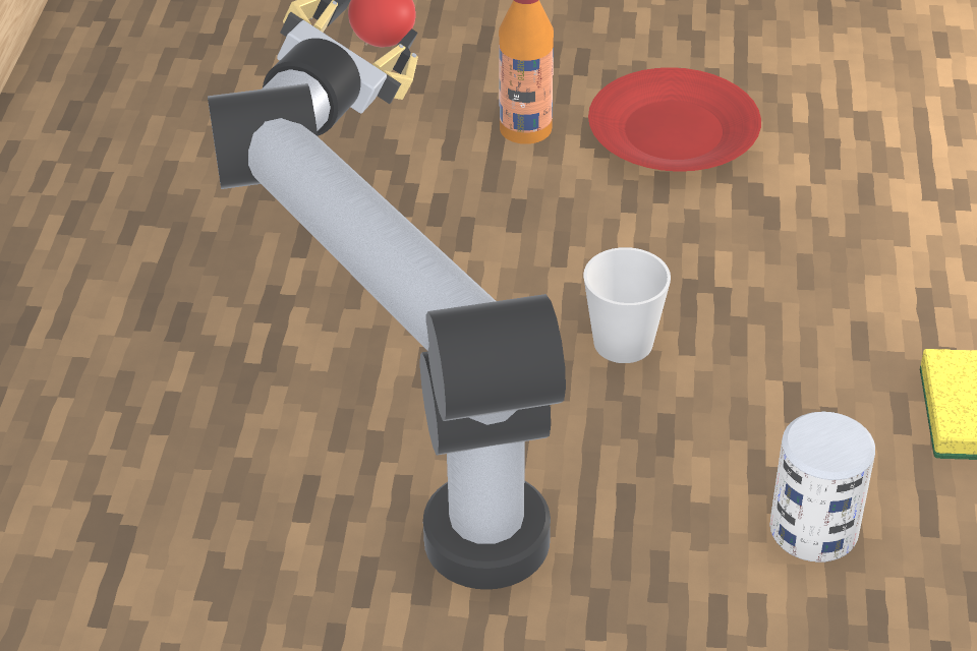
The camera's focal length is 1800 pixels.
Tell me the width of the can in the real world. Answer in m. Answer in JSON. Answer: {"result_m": 0.07}
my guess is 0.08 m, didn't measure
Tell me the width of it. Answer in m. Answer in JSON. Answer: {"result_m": 0.07}
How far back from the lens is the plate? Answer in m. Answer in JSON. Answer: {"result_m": 1.93}
